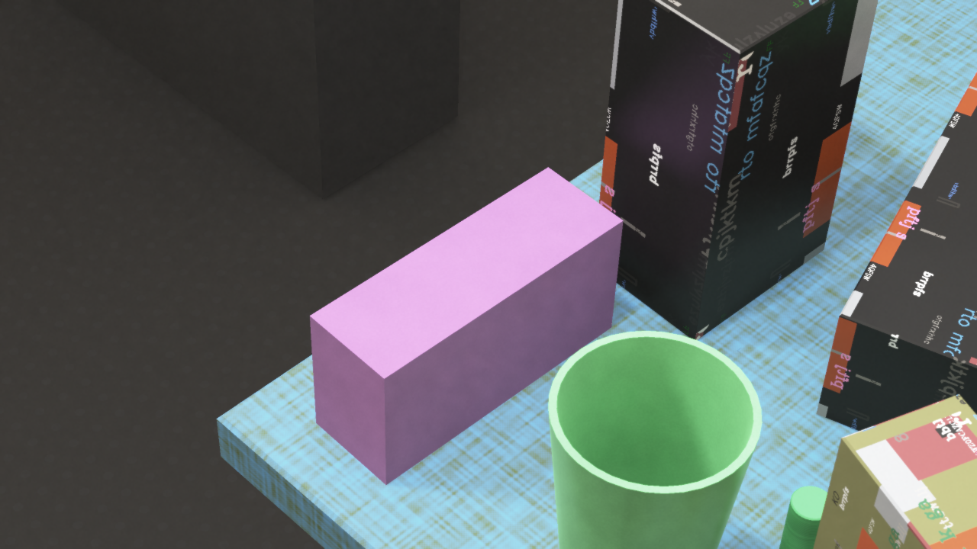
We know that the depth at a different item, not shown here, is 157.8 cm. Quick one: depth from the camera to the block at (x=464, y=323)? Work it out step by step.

Real size: about 15.7 cm
Edges: (316, 422), (614, 214)
Size in the image = sqrt((614 - 316)^2 + (422 - 214)^2) = 363 px
Focal length: about 1860 px
Depth = focal length * real size / size in the image = 1860 * 15.7 / 363 = 80.4 cm
